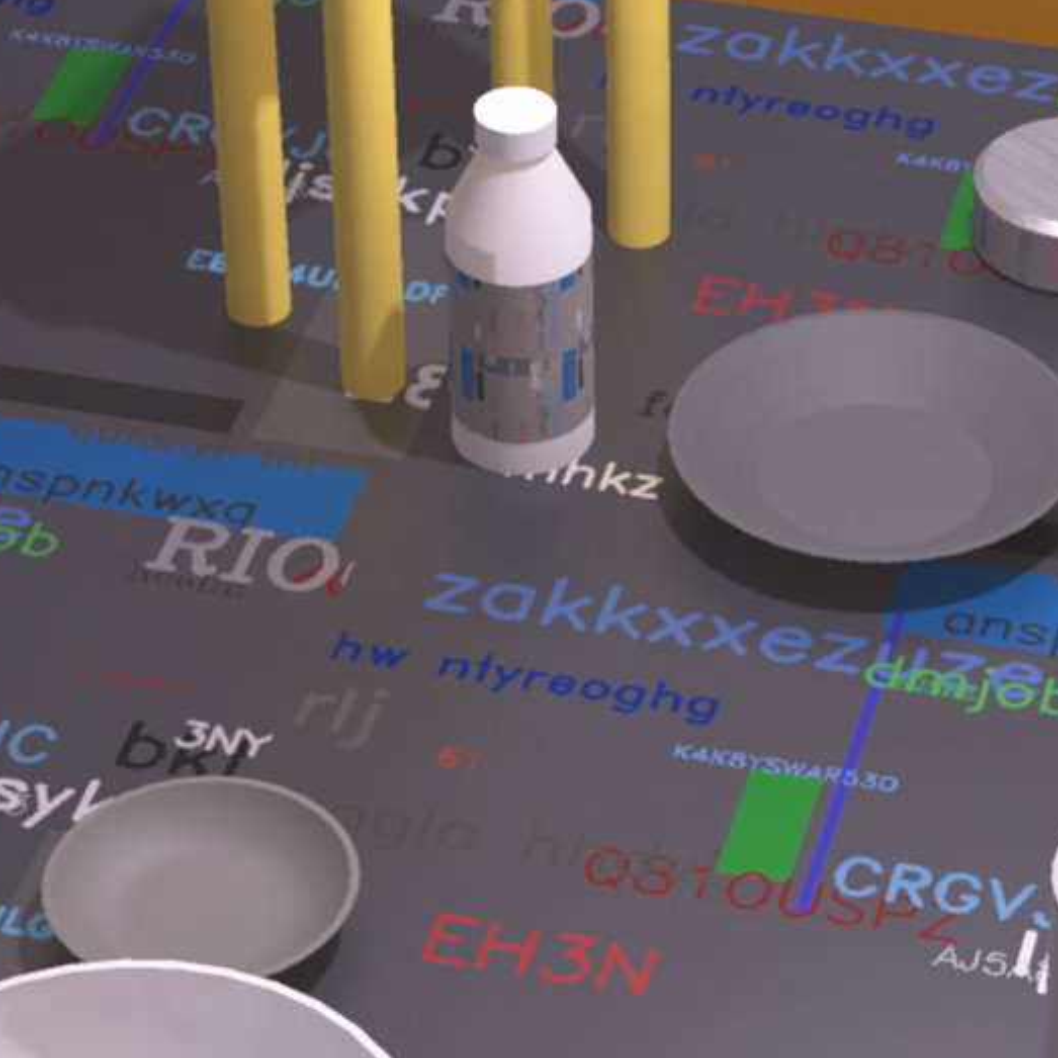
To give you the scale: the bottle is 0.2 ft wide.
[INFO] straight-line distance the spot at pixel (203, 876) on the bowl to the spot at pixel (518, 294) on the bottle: 1 ft
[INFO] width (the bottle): 0.2 ft
